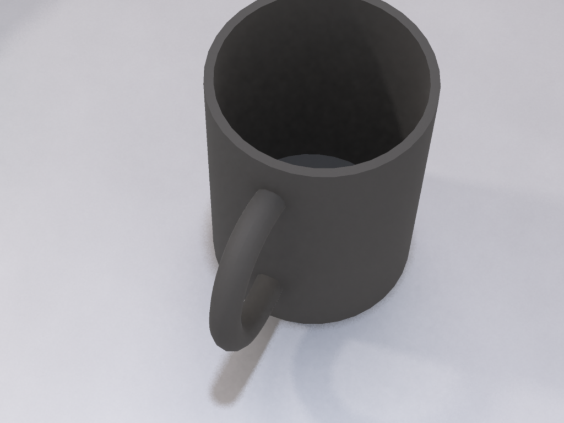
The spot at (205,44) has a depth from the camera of 0.524 m.
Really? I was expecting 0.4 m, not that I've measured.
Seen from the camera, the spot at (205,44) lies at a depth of 0.524 m.
